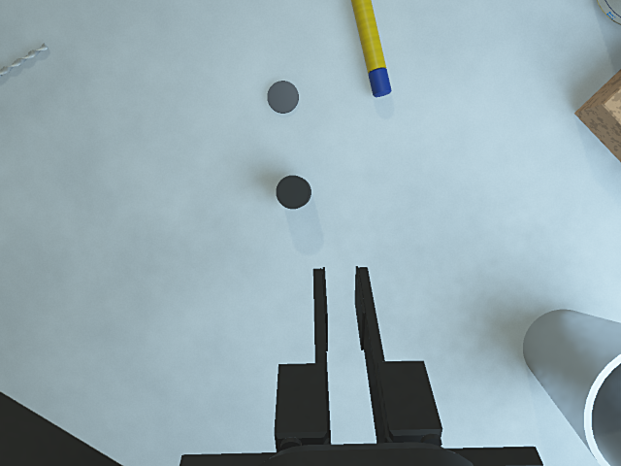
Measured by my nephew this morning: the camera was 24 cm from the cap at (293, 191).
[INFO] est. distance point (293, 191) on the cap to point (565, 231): 14.9 cm
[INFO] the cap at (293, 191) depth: 24 cm
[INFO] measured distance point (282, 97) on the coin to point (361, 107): 4.3 cm
